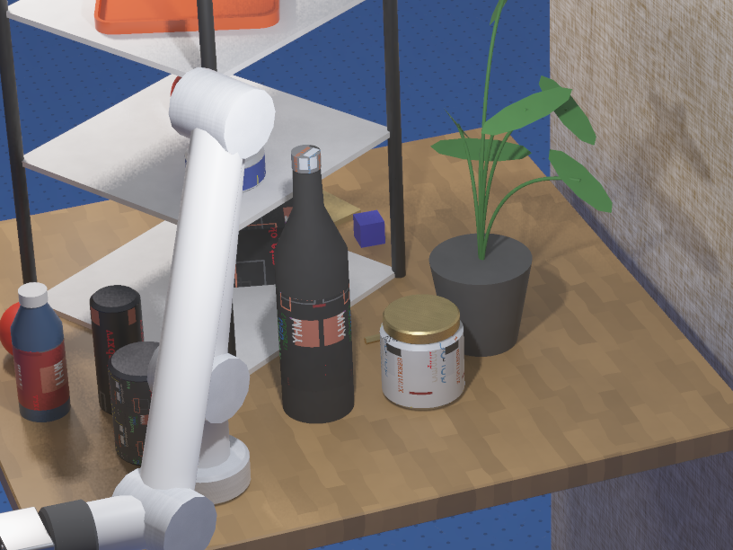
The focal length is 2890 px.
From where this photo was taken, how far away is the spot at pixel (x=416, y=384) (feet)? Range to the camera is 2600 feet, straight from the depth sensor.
It looks closer to 9.9 feet, so I'd double-check that 2600 feet.
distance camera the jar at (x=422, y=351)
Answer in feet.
Approximately 9.8 feet.
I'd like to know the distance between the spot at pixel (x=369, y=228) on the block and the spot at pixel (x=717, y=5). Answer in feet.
Approximately 1.7 feet.
